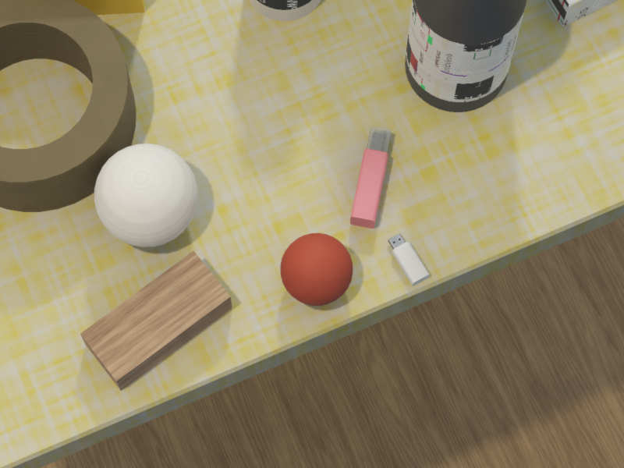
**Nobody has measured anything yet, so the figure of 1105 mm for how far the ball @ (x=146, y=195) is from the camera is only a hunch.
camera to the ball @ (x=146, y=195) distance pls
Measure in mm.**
906 mm

